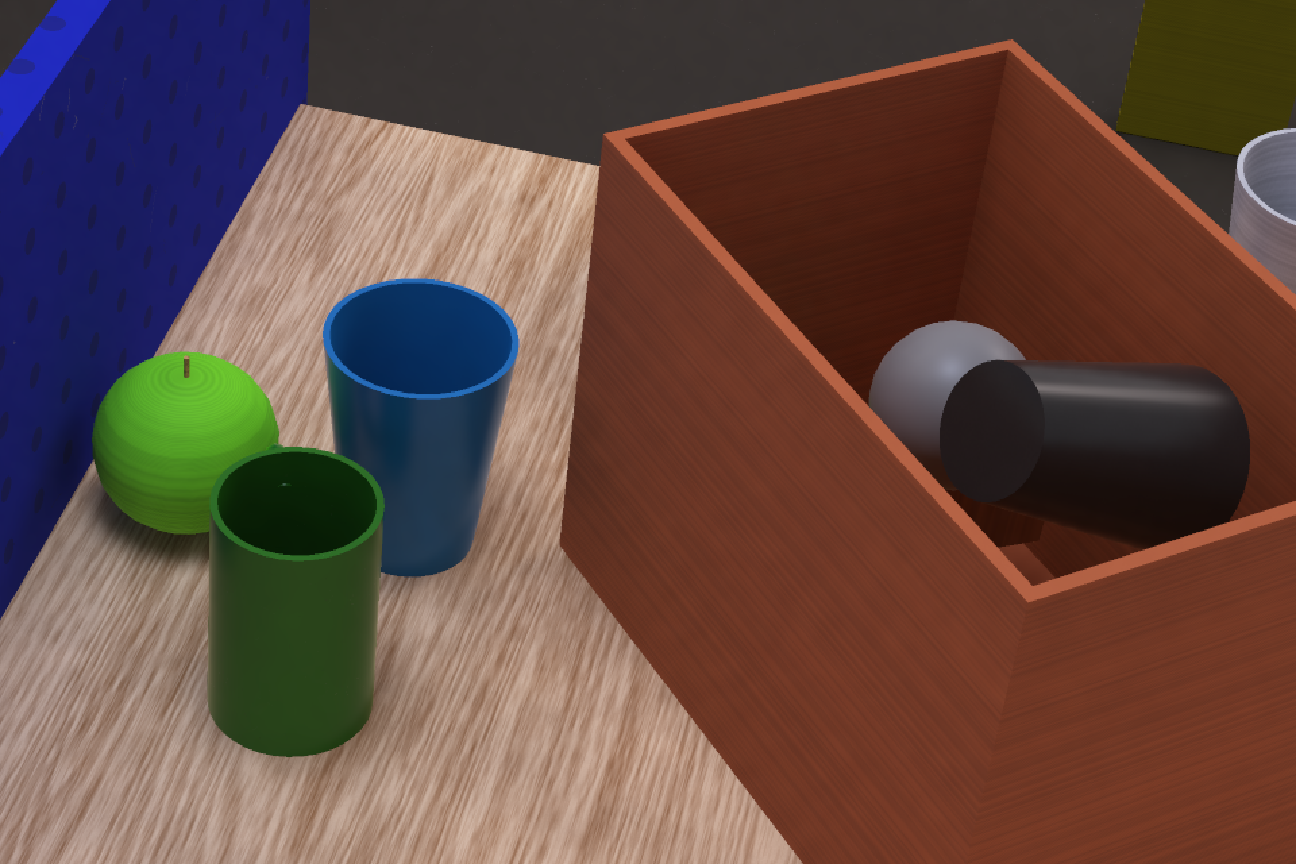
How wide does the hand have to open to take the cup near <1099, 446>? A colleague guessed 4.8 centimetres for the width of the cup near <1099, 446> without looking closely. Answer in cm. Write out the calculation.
Distance ≈ 116.8 cm
Edges: (1093, 535), (1096, 362)
Span in pixels = √((1096 − 1093)² + (535 − 362)²) = 173 px
Focal length ≈ 3110 px
True span = distance × span in pixels ÷ focal length = 116.8 × 173 ÷ 3110 = 6.5 cm
